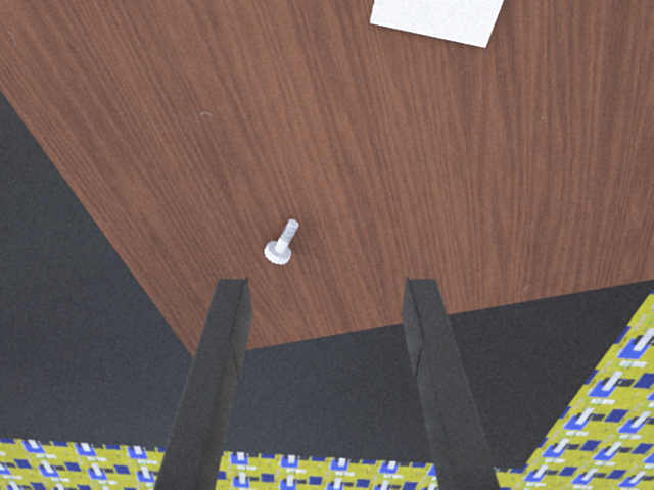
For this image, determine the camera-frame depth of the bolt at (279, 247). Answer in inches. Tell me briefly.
That's 12.5 in.
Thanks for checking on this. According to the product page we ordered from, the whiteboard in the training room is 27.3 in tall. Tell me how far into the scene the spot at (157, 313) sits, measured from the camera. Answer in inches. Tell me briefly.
About 15 in.
